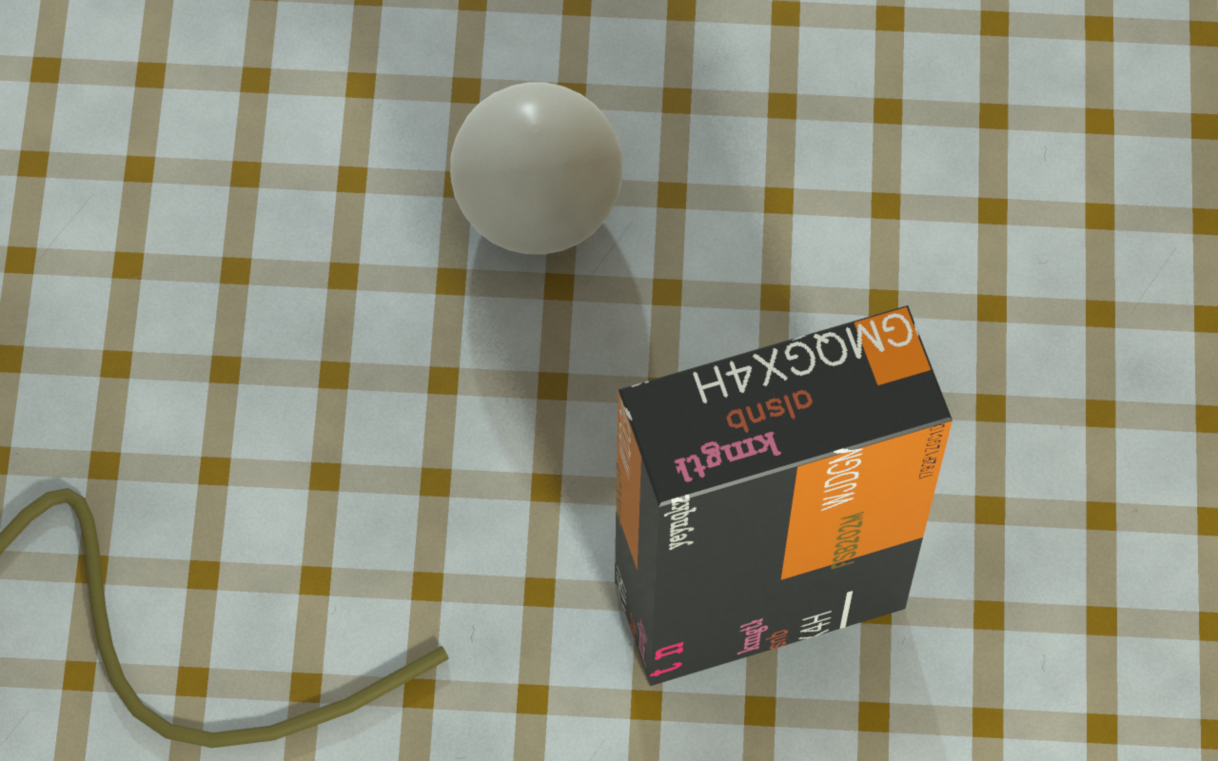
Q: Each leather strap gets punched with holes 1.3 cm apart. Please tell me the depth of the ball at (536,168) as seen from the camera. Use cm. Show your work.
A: Physical span ≈ 5.6 cm
Endpoints: (450, 167), (621, 167)
Span in the image = 621 − 450 = 171 px
Focal length ≈ 3470 px
Depth = focal length × physical span ÷ span in the image = 3470 × 5.6 ÷ 171 = 113.6 cm
